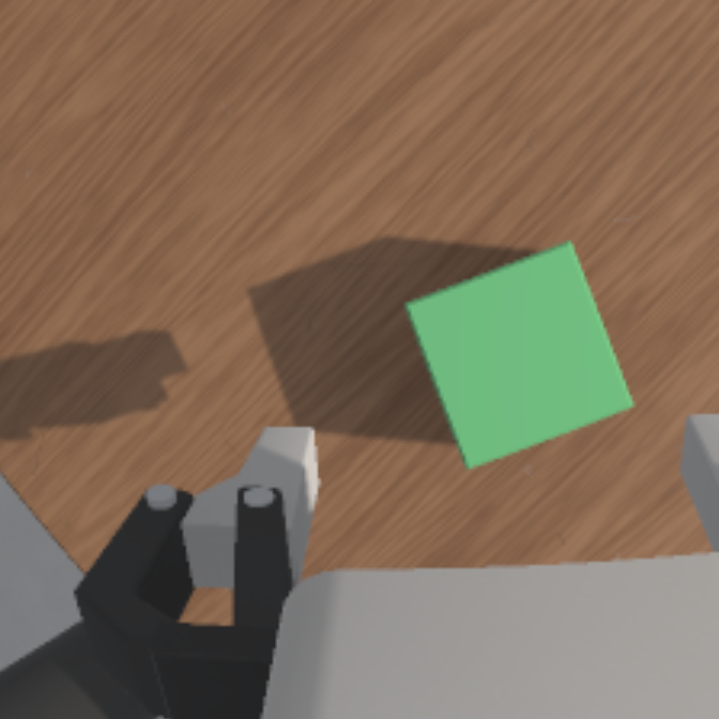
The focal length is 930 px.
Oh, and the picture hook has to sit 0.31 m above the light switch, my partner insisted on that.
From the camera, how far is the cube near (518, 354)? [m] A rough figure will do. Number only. 0.23
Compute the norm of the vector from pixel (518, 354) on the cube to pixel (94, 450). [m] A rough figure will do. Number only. 0.15
